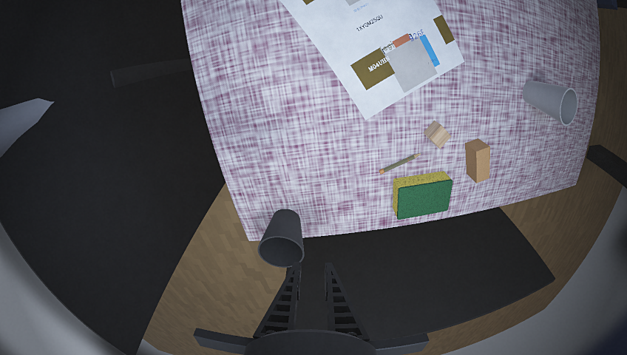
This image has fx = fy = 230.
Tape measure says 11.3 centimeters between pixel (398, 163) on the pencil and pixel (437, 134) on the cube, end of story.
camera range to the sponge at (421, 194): 50.2 centimeters
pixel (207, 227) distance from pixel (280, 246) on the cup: 151.5 centimeters
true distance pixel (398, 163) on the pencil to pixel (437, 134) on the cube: 11.3 centimeters
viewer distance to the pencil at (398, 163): 50.9 centimeters
